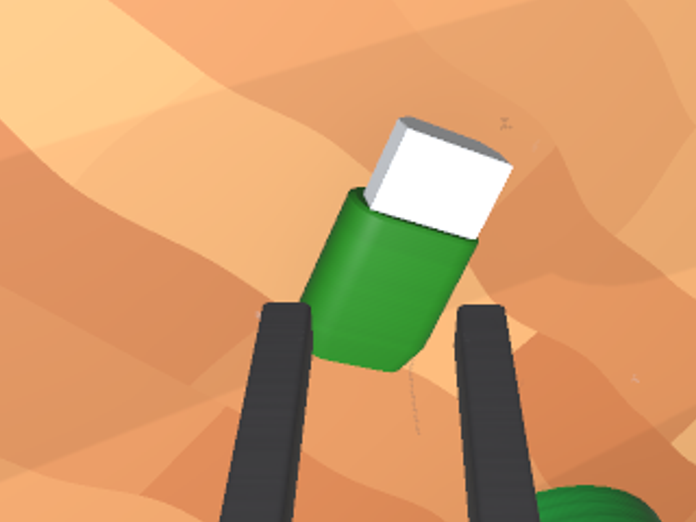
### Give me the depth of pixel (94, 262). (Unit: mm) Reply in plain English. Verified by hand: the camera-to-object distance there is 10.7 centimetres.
It's 107 millimetres away.

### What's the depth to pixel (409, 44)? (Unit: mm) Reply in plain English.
Depth: 99 millimetres.

